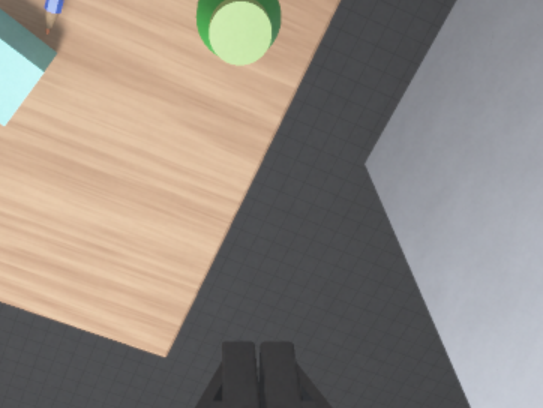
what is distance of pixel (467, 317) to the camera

That's 81.8 cm.

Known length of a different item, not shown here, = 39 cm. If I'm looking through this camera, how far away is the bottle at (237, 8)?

36.2 cm, roughly.

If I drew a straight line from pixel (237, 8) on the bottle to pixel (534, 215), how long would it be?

Roughly 51.1 cm in a straight line.

